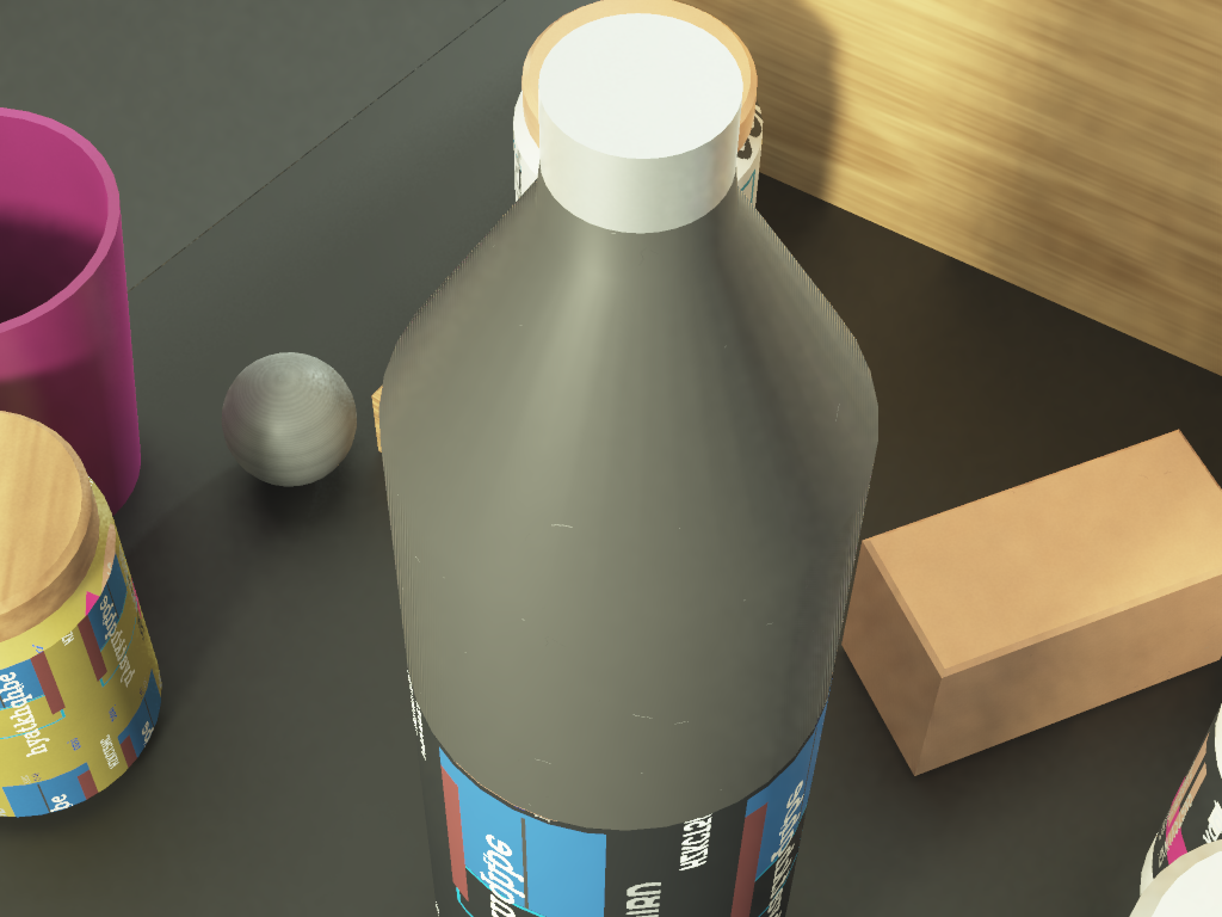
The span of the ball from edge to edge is 3.9 centimeters.
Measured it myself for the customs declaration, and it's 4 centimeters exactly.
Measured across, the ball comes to 4 centimeters.
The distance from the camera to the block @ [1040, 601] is 58.4 centimeters.
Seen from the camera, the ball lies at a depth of 64.3 centimeters.
